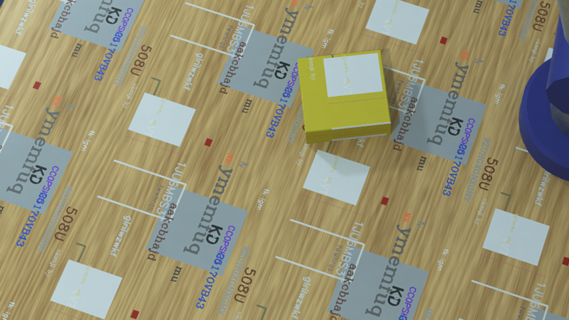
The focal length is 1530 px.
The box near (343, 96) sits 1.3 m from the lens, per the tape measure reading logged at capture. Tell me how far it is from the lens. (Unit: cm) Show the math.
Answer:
Depth = 130.0 cm (given)
There's nothing to calculate: the depth is 130.0 cm.
